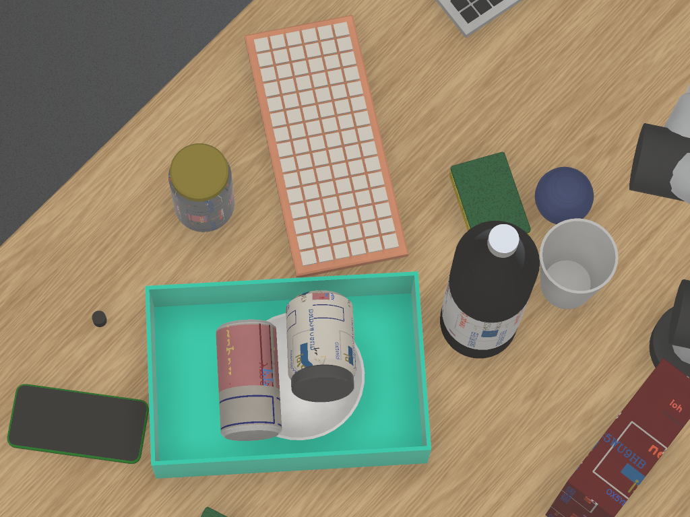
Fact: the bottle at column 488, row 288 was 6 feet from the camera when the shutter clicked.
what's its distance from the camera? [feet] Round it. 6 feet
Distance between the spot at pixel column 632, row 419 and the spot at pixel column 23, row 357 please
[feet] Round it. ~2 feet
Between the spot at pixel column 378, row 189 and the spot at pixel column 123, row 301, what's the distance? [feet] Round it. ~1 foot
